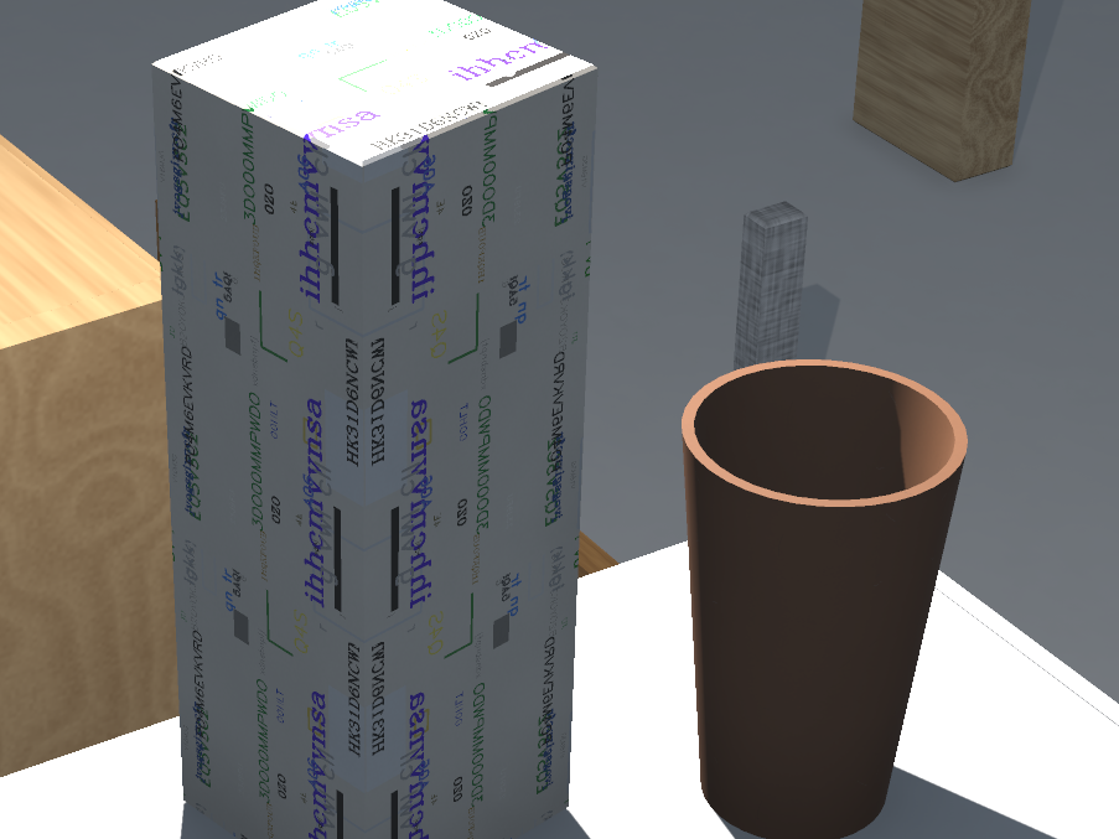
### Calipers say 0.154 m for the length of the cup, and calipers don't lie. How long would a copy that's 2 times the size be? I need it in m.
0.308 m

